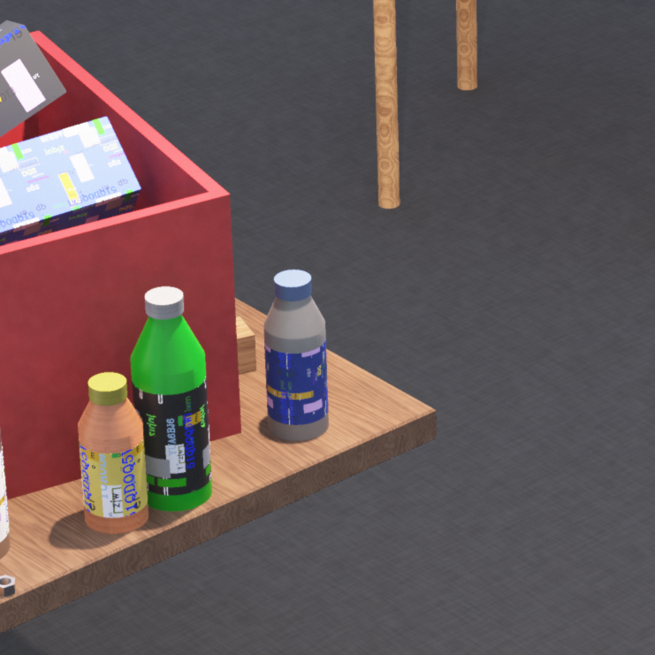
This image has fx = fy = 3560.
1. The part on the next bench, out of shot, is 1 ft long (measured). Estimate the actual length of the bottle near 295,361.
I make the bottle near 295,361 about 0.5 ft.
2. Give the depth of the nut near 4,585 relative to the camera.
Approximately 9 ft.
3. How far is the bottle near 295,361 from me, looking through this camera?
Roughly 9.5 ft.
